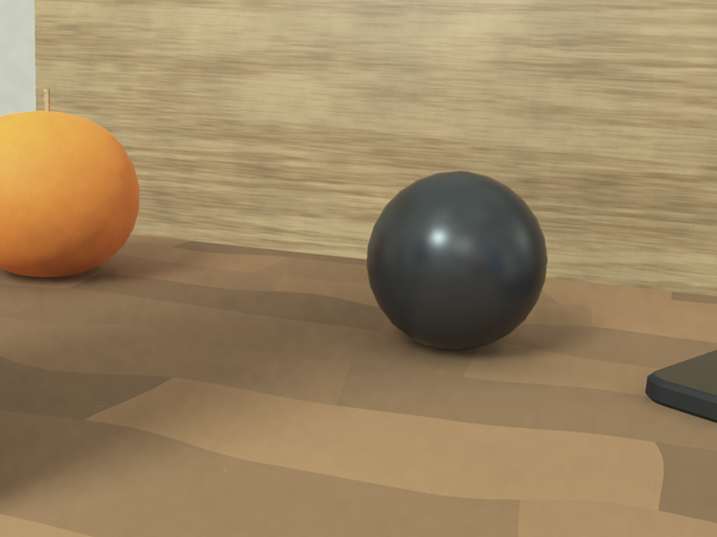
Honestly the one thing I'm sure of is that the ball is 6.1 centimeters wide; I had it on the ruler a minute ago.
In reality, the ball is 6.1 centimeters wide.
